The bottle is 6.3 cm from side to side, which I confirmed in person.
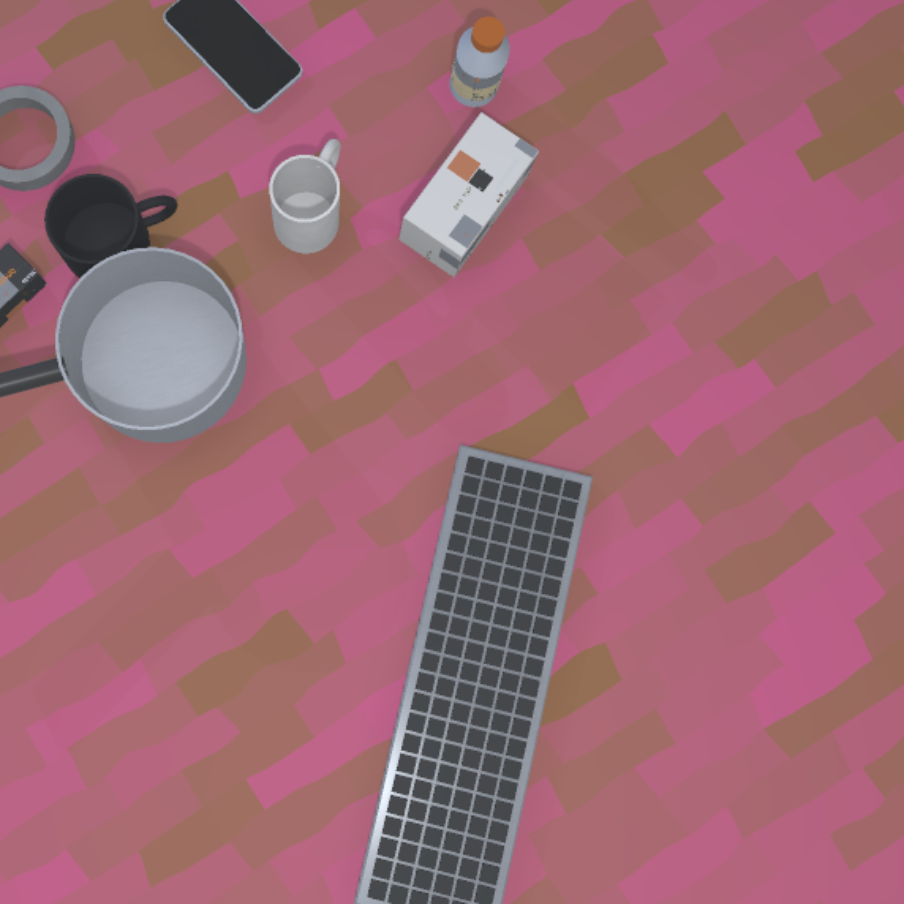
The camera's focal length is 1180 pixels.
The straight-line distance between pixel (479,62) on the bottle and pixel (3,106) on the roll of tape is 62.1 cm.
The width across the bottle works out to 6.3 cm.
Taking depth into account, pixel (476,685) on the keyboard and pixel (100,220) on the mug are 76.2 cm apart.
